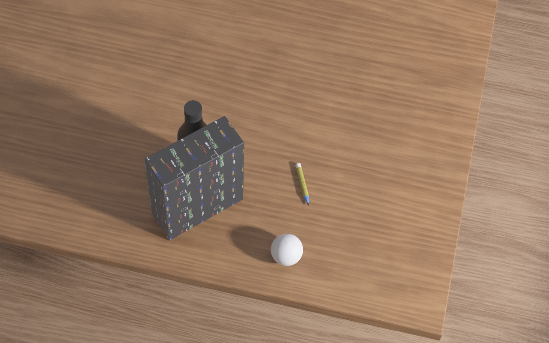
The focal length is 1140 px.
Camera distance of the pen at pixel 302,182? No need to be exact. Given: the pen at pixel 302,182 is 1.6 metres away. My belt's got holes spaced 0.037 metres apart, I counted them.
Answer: 1.6 metres
